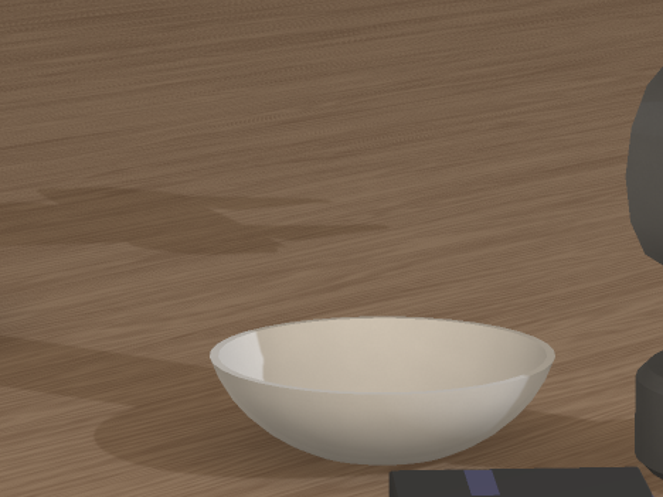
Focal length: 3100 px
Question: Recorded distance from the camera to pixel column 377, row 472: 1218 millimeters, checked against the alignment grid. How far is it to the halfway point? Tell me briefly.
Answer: That comes to 609 millimeters.

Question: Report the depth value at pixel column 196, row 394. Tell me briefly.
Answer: The camera is 1345 millimeters from pixel column 196, row 394.

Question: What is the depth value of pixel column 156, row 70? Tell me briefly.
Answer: Depth: 2354 millimeters.

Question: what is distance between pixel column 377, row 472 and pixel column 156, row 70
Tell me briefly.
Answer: It comes to 1167 millimeters.

